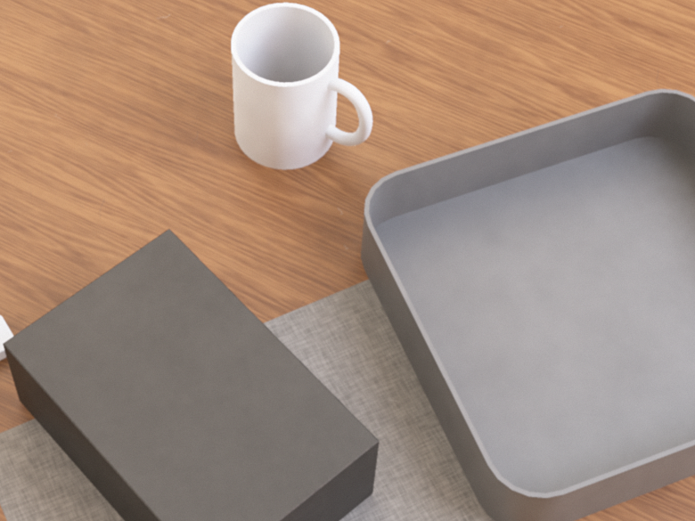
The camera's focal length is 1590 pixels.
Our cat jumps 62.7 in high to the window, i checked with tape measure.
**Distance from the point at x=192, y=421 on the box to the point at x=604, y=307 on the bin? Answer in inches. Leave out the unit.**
13.3

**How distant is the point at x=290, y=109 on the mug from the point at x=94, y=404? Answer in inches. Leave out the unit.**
11.2

